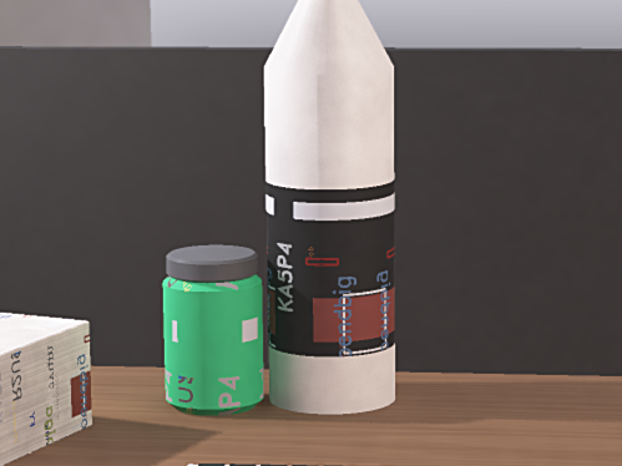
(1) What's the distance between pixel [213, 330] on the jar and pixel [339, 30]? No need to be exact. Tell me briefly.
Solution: approx 0.2 m
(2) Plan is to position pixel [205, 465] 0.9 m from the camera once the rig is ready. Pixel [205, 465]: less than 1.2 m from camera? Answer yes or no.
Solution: No
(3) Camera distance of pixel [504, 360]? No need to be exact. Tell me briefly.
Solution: Roughly 2.1 m.
